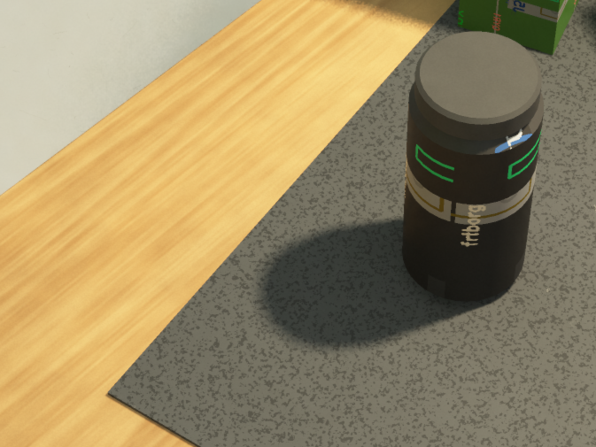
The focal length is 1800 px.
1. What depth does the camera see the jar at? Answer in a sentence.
The camera is separated from the jar by 83.1 centimetres.
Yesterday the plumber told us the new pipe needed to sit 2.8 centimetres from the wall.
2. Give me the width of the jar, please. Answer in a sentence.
The true width of the jar is 6.2 centimetres.
